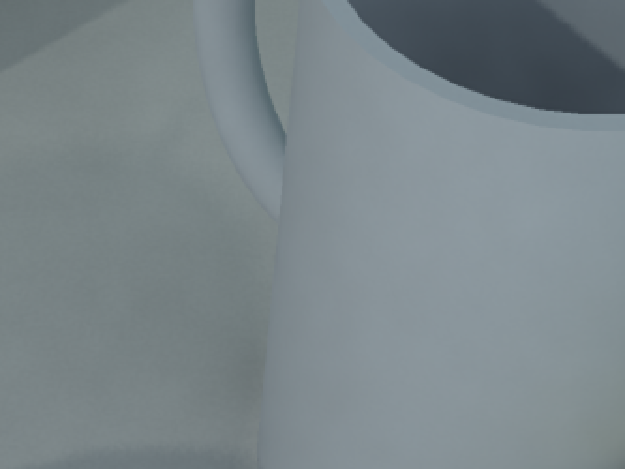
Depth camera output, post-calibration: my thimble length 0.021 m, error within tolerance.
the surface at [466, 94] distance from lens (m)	0.258
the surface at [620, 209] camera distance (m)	0.265
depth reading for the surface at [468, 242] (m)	0.27
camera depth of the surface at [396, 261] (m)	0.279
